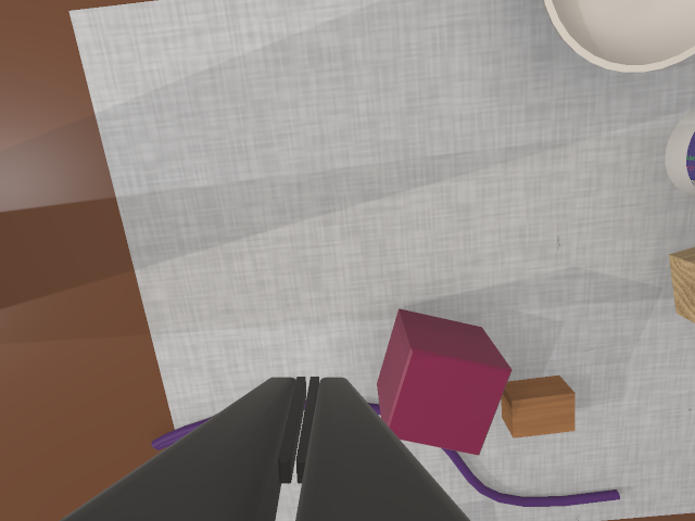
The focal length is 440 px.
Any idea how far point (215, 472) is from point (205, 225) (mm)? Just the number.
196
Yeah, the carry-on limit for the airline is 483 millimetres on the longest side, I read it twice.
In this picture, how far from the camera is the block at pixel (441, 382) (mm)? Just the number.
209
